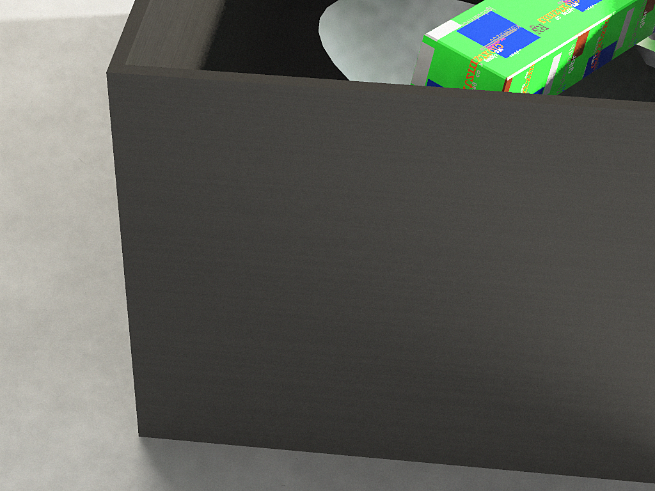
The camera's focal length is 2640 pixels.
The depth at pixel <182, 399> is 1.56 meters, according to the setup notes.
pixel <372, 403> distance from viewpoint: 1.54 meters
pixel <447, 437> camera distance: 1.55 meters
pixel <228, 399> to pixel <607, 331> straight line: 0.23 meters
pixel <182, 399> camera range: 1.56 meters
